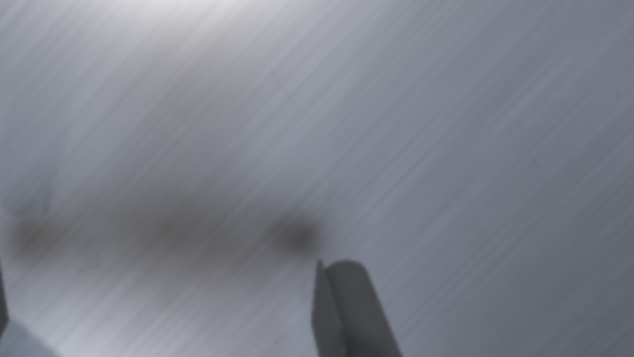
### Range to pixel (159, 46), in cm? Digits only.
14

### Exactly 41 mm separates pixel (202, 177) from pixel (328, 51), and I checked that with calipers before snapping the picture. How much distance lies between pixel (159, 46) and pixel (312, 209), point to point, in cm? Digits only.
5.2

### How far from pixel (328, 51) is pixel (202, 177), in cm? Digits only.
4.1

